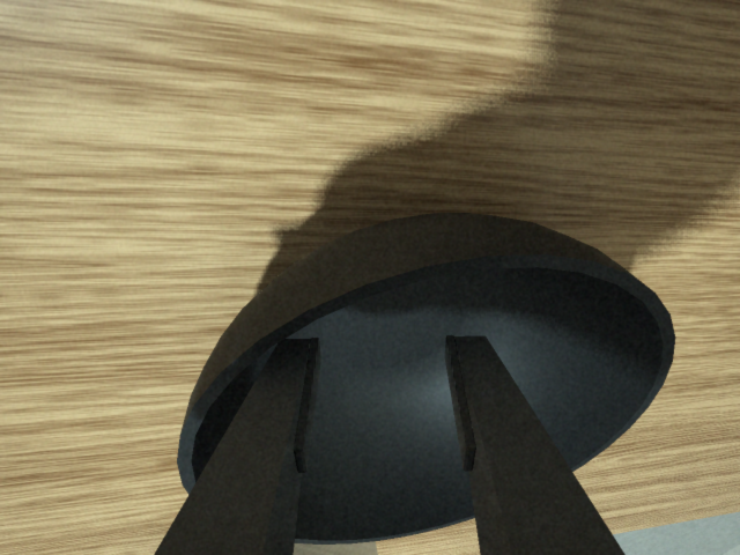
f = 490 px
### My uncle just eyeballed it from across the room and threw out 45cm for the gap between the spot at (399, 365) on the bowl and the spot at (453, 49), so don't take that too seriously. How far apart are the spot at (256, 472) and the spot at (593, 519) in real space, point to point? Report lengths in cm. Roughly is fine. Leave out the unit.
5

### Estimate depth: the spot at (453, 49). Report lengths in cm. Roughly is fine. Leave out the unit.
11

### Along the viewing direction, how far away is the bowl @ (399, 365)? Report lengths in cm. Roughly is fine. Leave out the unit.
17

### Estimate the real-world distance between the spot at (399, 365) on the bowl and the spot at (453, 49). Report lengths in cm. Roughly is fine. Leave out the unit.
11

